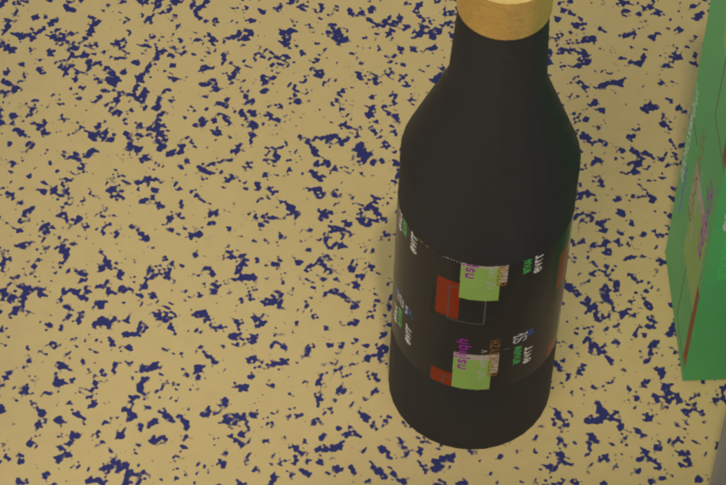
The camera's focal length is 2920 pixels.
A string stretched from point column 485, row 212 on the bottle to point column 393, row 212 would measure 179mm.
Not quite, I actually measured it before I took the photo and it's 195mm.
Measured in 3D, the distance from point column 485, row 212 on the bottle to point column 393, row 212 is 195mm.
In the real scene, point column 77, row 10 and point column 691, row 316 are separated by 318mm, point to point.
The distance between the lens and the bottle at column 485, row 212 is 1034mm.
